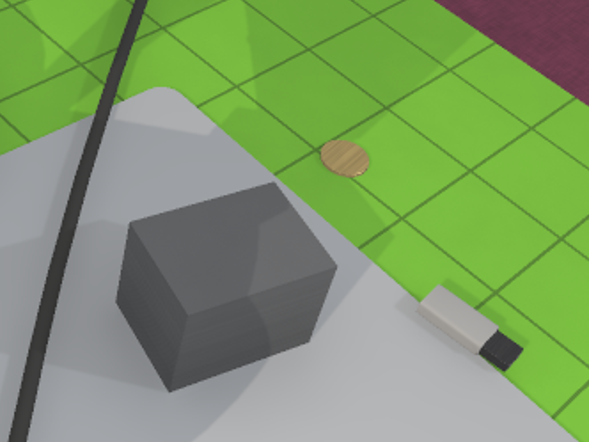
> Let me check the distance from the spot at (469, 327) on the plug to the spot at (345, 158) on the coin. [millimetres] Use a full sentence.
The segment joining the spot at (469, 327) on the plug and the spot at (345, 158) on the coin has a length of 102 mm.
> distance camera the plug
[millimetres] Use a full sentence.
The plug has a depth from the camera of 437 mm.
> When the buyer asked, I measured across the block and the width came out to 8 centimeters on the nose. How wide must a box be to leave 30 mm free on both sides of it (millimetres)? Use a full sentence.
That comes to 140 mm.
